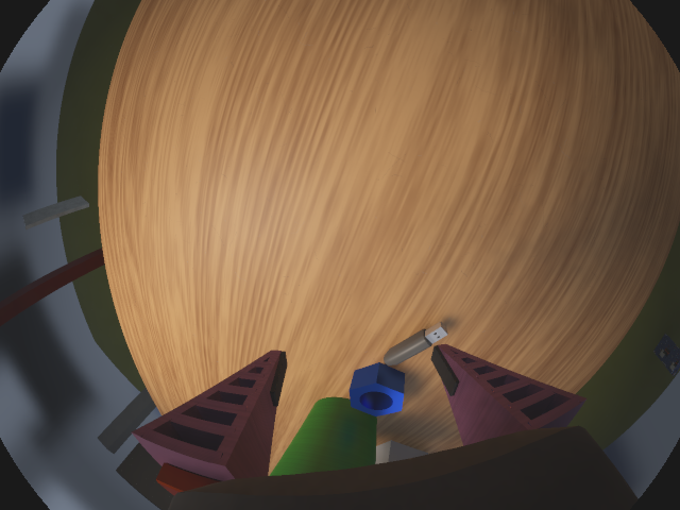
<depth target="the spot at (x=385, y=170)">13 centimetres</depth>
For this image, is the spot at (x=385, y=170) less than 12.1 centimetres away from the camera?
no
